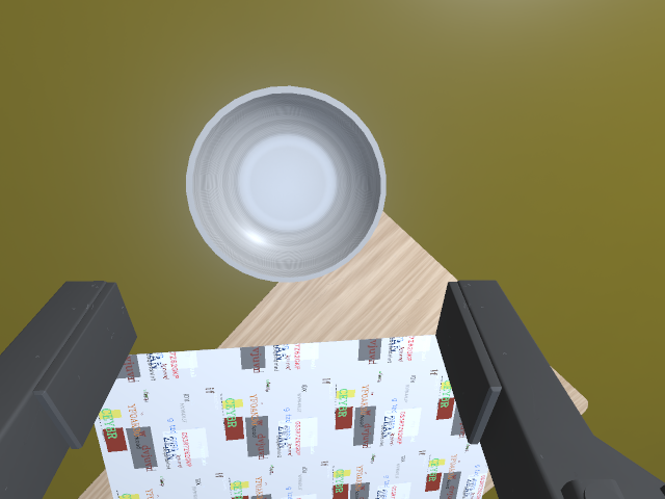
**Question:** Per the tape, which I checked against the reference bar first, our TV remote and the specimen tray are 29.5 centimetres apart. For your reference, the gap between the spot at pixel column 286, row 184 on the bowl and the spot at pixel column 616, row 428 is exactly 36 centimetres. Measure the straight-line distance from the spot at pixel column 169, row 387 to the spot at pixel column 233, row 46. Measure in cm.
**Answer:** ~21.3 cm

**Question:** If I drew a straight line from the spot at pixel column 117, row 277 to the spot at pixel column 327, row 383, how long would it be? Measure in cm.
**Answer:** ~15.4 cm

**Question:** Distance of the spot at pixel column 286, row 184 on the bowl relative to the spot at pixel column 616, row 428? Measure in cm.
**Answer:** 36 cm

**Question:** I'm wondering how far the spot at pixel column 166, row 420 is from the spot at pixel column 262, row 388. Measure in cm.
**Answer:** ~6.9 cm

